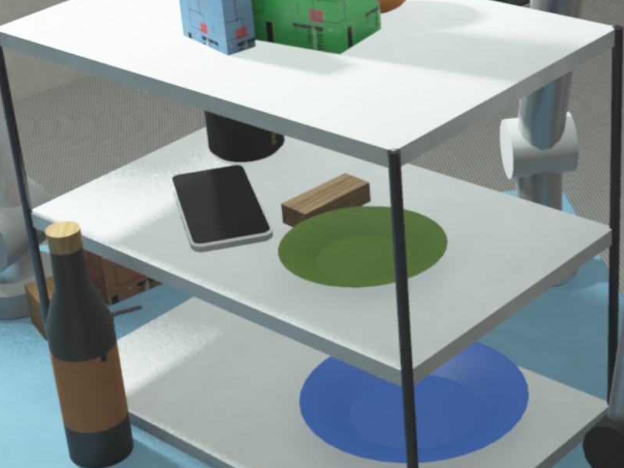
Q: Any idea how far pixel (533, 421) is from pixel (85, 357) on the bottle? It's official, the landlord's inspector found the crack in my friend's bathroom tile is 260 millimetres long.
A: ~403 millimetres.
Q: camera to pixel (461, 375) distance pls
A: ~1407 millimetres.
